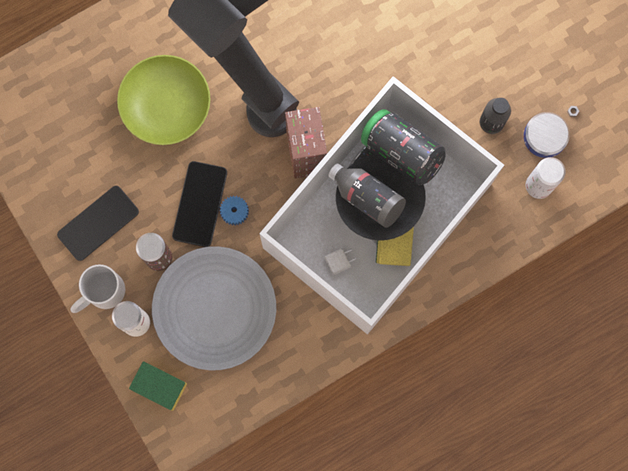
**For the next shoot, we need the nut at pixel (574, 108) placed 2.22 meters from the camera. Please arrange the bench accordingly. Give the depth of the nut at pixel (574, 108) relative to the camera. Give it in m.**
2.53

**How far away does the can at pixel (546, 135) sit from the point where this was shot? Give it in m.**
2.49

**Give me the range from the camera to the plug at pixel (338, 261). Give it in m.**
2.46

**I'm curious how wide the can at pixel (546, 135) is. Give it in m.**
0.09

